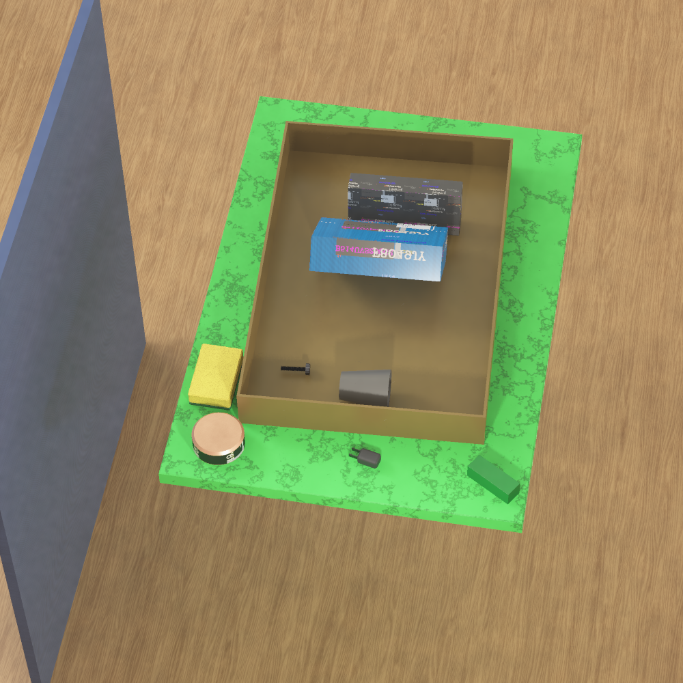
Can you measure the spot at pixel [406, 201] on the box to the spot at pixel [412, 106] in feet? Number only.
4.5
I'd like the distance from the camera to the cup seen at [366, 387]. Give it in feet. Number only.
12.5
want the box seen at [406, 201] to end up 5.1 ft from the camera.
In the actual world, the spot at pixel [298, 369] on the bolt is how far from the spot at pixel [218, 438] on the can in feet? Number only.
0.7
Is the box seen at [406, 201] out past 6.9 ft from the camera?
yes
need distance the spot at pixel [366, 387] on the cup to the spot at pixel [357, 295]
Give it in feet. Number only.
0.8
